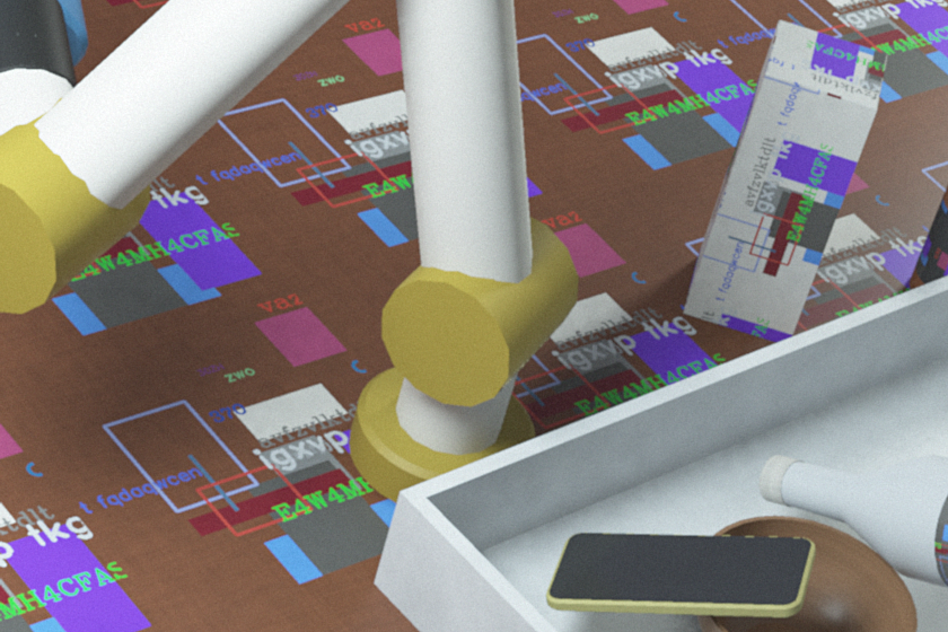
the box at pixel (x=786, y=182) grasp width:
0.08 m
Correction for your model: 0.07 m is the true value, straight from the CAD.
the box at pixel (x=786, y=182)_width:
0.07 m
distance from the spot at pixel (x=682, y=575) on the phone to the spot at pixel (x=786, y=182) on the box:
0.3 m
